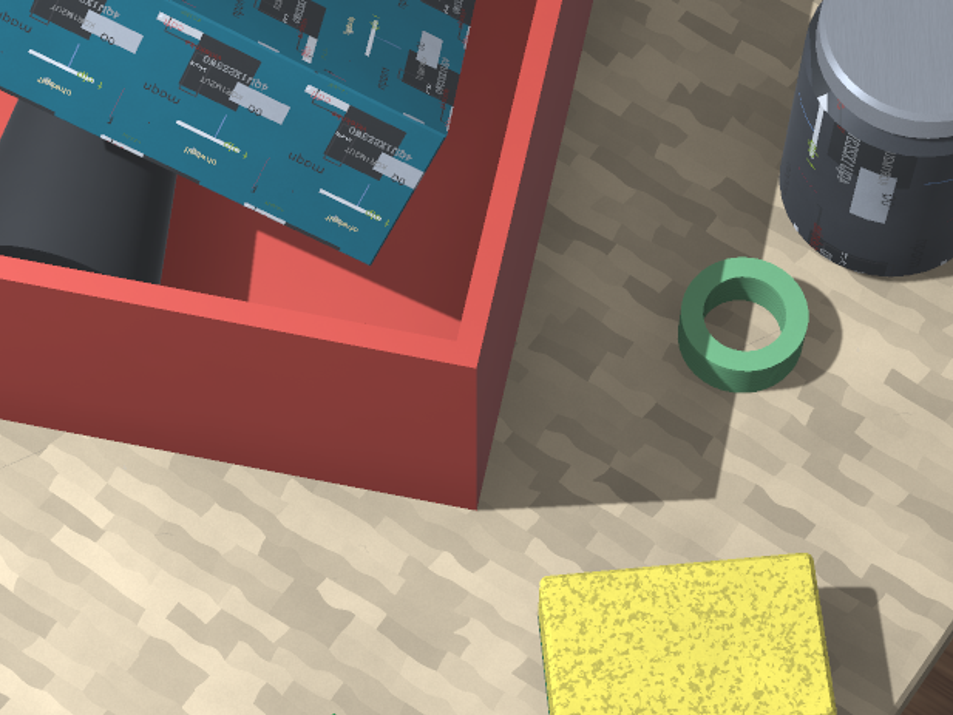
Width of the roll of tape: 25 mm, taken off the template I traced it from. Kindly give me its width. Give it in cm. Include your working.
Actual span ≈ 2.5 cm (your figure)
Answer: 2.5 cm
